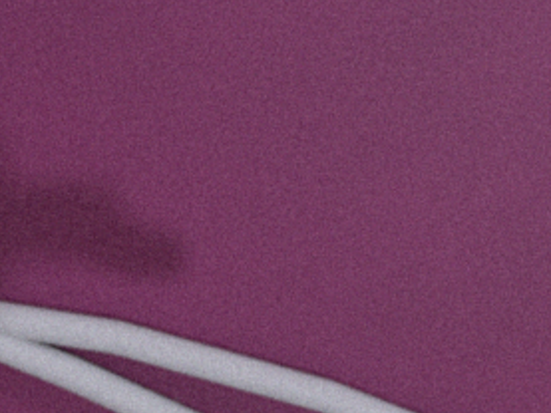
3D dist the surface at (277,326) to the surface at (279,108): 4.1 cm
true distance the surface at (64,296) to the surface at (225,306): 3 cm
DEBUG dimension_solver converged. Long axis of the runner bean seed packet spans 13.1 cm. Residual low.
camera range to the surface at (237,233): 22.7 cm
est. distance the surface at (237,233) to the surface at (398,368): 4 cm
